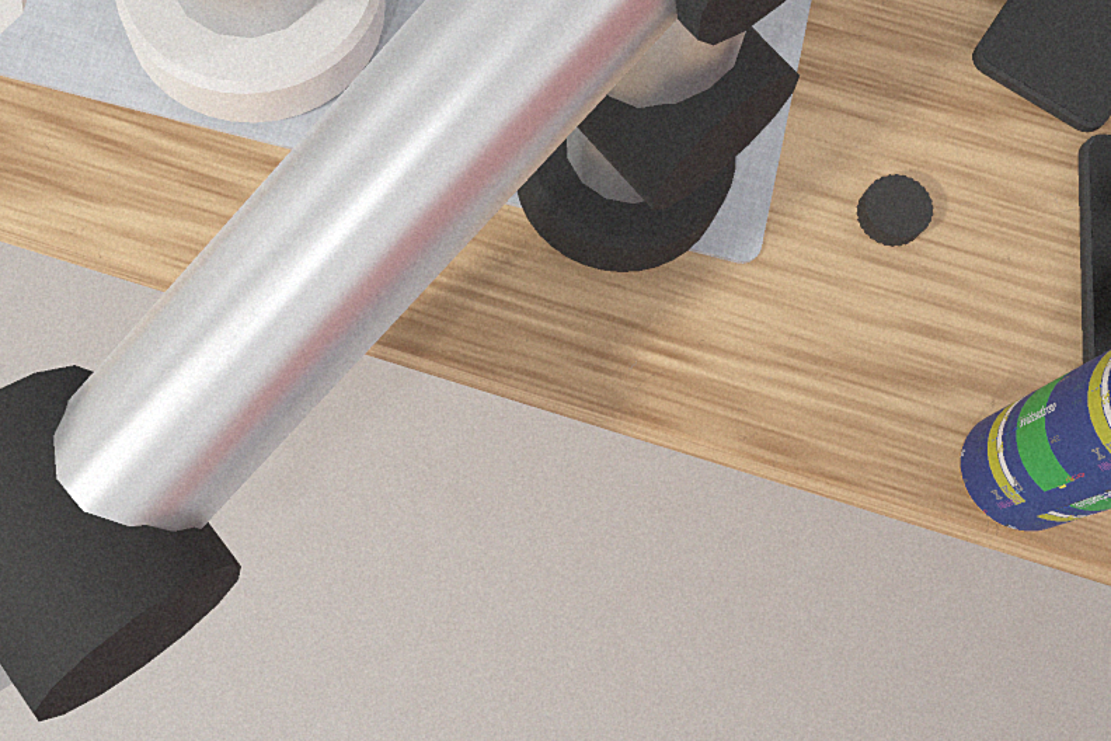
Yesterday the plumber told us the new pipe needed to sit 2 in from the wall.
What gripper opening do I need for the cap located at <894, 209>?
Looks like 1.3 in.

